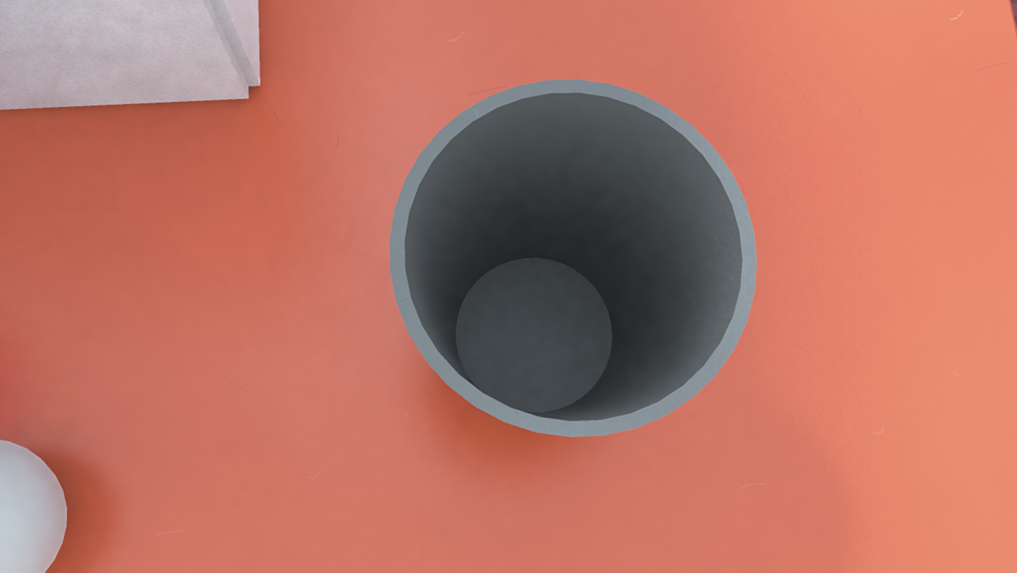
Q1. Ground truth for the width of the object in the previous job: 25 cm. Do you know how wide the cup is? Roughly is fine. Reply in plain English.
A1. About 7 cm across.

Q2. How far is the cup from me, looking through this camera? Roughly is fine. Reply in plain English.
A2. About 28 cm from the camera.

